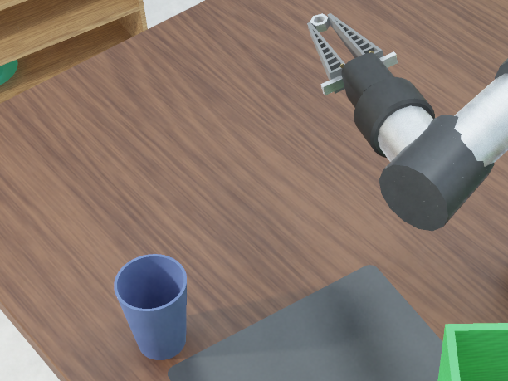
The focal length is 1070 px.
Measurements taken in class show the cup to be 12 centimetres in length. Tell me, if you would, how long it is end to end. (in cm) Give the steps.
Real span = 12.0 cm (as stated)
There's nothing to calculate: the length is 12.0 cm.
